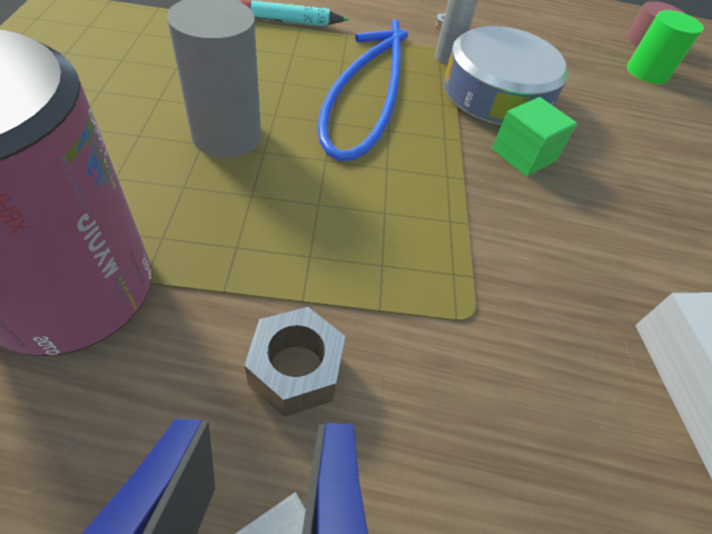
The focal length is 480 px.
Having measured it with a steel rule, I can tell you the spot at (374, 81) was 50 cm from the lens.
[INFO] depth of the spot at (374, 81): 50 cm.
